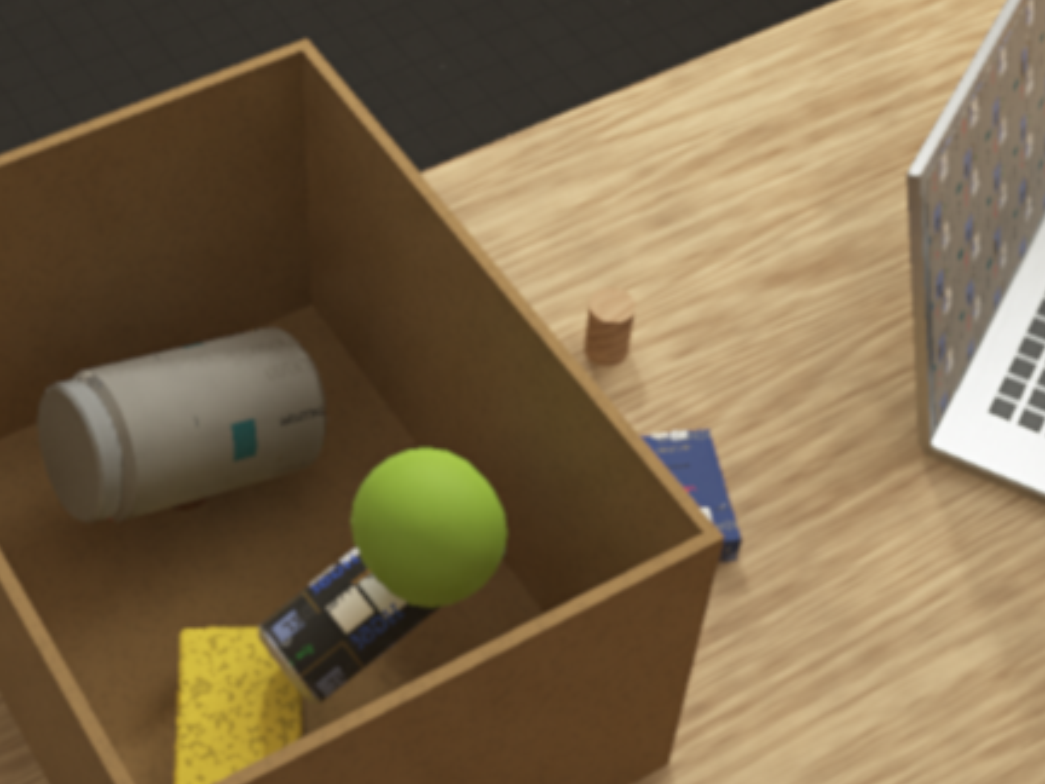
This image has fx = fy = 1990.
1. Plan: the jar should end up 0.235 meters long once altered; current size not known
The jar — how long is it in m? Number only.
0.161
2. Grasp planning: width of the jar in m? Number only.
0.084
